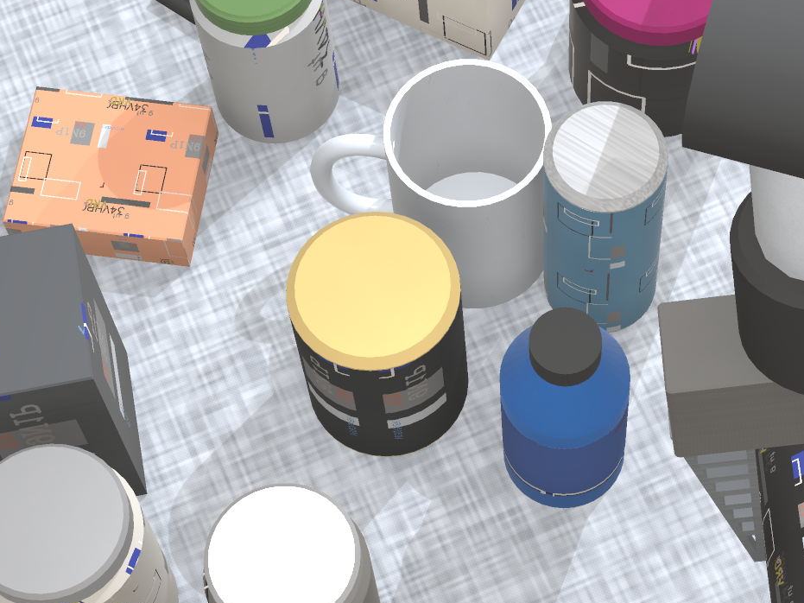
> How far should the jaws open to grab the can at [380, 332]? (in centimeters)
roughly 7.2 centimetres
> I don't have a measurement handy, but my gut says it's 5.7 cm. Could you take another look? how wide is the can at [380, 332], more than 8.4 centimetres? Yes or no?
no
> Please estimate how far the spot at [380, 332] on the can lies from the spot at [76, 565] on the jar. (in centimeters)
roughly 15.8 centimetres
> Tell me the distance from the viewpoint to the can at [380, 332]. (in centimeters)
roughly 96.7 centimetres
